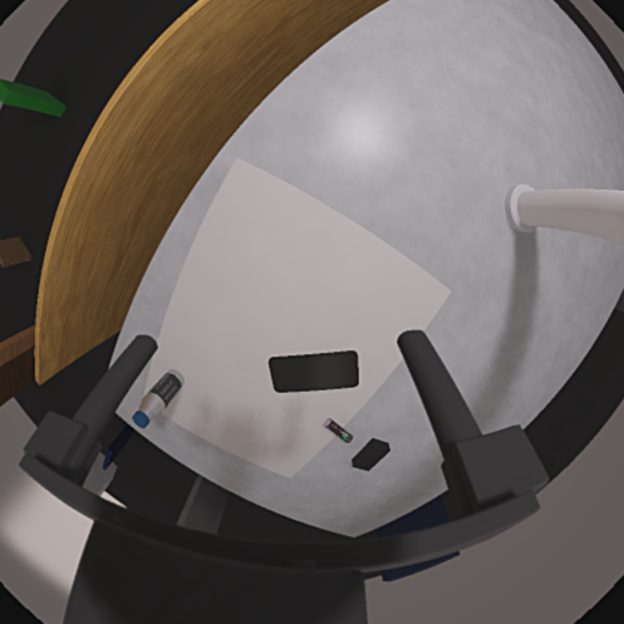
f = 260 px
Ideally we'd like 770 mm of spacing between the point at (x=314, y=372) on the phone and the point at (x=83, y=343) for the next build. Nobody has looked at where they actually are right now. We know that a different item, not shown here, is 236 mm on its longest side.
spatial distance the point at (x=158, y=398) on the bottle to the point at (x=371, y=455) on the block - 441 mm
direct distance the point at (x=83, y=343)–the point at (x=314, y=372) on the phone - 685 mm
